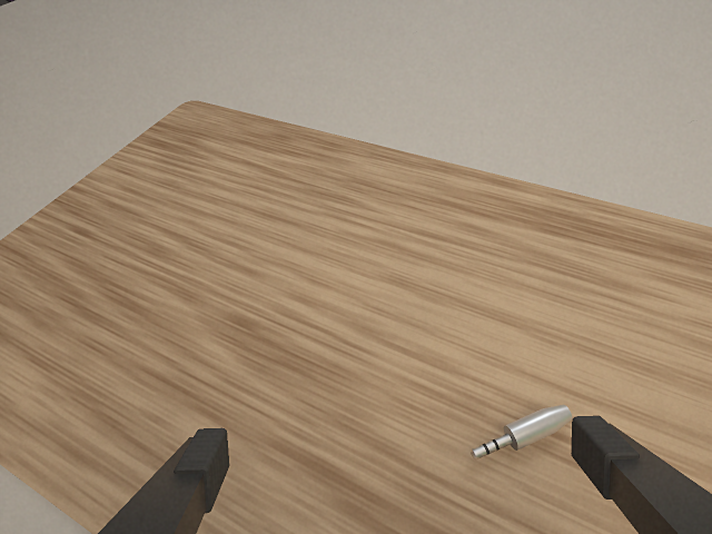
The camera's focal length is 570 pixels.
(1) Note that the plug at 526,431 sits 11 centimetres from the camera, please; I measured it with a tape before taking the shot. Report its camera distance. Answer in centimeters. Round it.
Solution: 11
